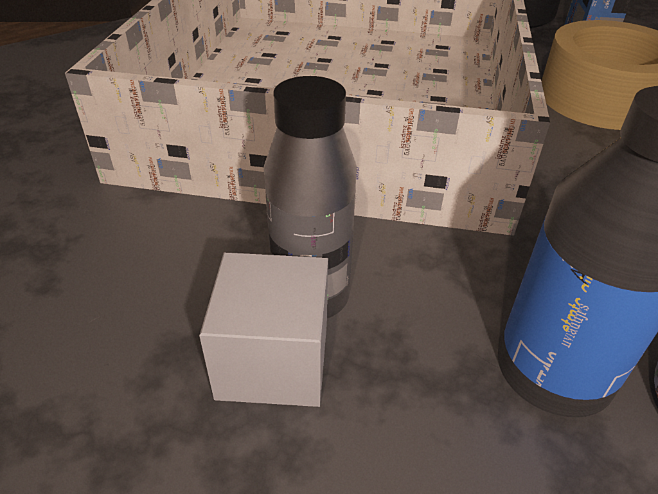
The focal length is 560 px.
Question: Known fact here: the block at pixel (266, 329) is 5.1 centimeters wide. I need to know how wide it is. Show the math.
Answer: Actual span = 5.1 cm (from the question)
No estimate is needed, so the answer is 5.1 cm.
